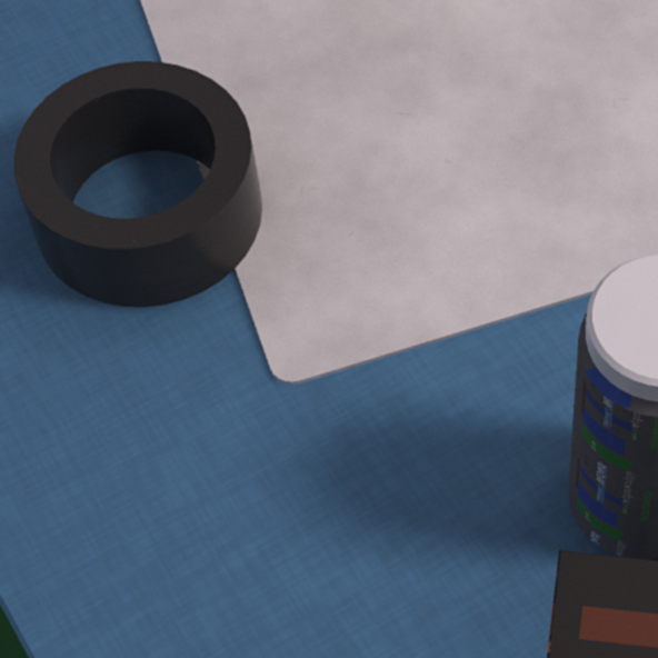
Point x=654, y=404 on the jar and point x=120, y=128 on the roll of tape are 34.4 centimetres apart.
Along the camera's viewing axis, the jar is 71.7 centimetres out.
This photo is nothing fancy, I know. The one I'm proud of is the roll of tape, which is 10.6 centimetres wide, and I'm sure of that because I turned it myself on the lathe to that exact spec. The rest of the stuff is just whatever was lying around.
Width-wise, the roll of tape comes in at 10.6 centimetres.
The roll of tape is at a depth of 92.3 centimetres.
